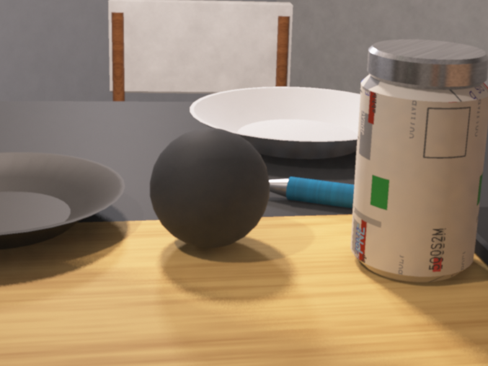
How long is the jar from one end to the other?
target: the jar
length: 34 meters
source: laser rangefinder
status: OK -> I think there's been a mix-up: it looks like 0.13 meters, not 34 meters.
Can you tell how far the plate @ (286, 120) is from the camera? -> Somewhere near 0.76 meters.
